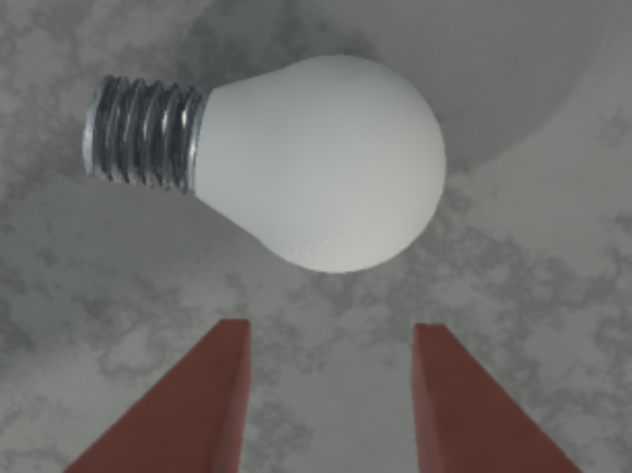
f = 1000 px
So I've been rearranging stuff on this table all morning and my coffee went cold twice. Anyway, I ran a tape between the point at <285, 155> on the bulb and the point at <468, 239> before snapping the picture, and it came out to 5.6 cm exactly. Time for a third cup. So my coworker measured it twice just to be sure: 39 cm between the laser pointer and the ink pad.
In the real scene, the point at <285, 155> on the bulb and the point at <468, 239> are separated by 5.6 cm, point to point.
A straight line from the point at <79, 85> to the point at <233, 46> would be 3.2 cm long.
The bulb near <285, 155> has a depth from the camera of 16.1 cm.
